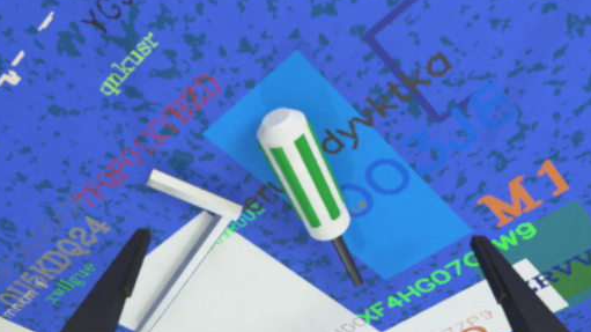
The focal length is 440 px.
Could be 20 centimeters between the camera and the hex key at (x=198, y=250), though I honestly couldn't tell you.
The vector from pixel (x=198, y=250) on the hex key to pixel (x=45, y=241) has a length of 5.4 centimeters.
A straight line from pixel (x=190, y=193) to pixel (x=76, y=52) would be 5.1 centimeters long.
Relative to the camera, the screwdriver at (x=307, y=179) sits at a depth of 12.4 centimeters.
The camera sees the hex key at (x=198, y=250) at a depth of 15.2 centimeters.
